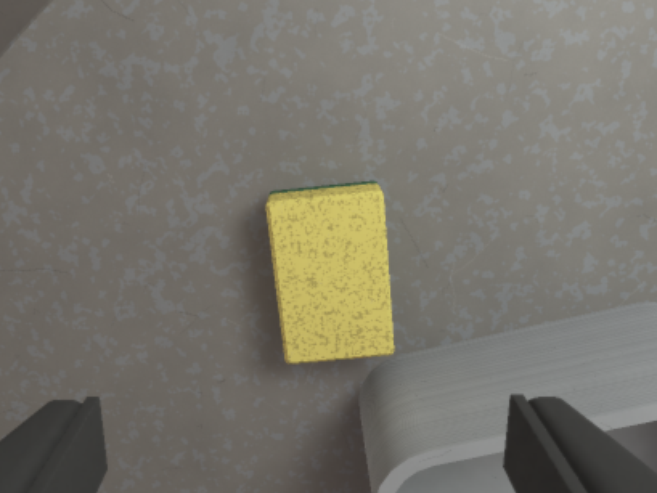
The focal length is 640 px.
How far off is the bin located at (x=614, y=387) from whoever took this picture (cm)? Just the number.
28.2
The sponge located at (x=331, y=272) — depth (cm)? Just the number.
30.9
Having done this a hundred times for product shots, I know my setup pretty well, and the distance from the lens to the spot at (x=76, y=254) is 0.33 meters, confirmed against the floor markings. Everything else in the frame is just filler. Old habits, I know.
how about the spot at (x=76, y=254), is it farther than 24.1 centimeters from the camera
Yes.
